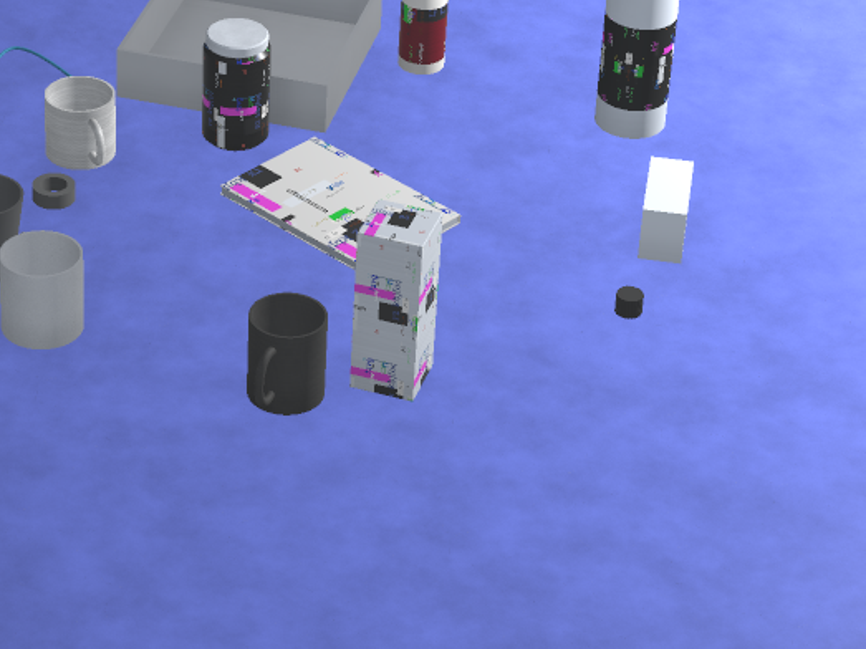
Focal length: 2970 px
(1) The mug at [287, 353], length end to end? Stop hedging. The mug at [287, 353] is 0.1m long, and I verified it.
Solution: 0.1m
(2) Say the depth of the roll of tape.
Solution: 2.7m
